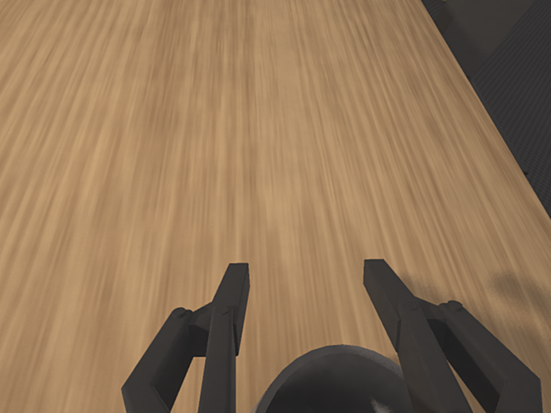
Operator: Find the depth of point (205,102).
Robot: 0.318 metres
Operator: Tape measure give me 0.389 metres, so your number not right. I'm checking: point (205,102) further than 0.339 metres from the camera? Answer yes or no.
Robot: Yes
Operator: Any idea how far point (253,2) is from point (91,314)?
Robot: 0.526 metres
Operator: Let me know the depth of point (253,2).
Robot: 0.538 metres
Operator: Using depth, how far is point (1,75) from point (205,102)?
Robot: 0.216 metres
